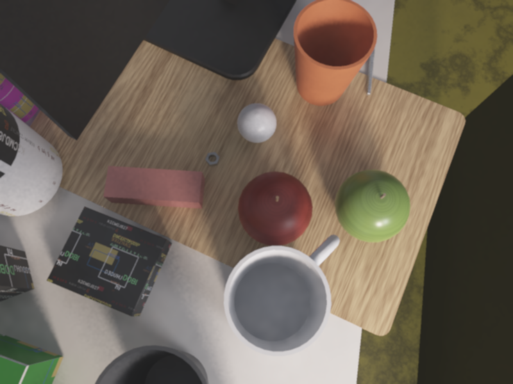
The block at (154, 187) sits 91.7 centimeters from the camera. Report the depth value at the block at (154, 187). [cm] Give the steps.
Depth = 91.7 cm (from the question)
So the depth is 91.7 cm.
